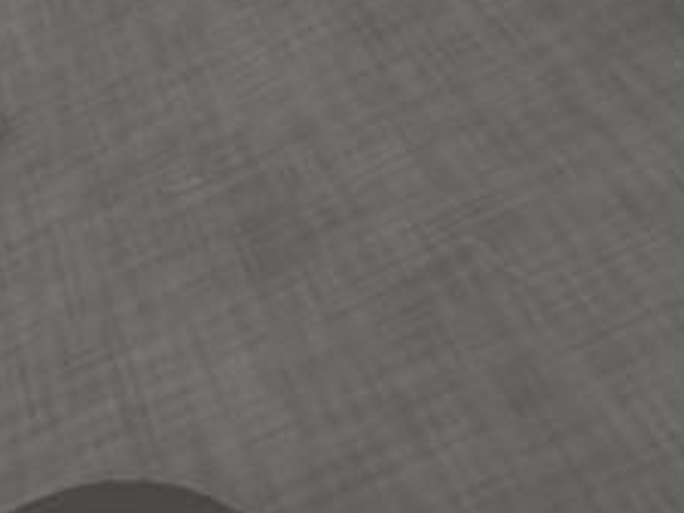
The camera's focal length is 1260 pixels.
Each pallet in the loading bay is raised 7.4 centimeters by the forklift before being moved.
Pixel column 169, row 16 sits 37.5 centimeters from the camera.
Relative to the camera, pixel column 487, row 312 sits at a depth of 27.4 centimeters.
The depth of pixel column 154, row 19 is 37.7 centimeters.
